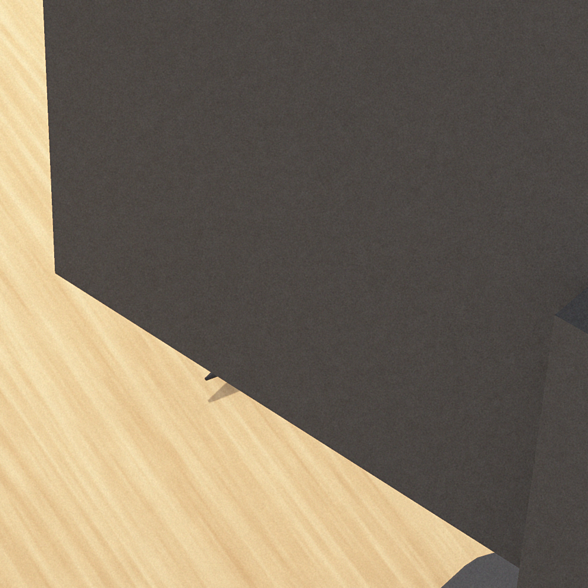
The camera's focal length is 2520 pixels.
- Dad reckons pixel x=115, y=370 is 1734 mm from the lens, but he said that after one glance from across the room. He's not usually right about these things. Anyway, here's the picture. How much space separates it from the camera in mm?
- The camera depth at pixel x=115, y=370 is 1248 mm.
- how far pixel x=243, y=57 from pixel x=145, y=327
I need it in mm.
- The direct distance between pixel x=243, y=57 and pixel x=145, y=327 works out to 185 mm.
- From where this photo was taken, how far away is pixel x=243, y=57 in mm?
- Along the camera's viewing axis, pixel x=243, y=57 is 962 mm out.
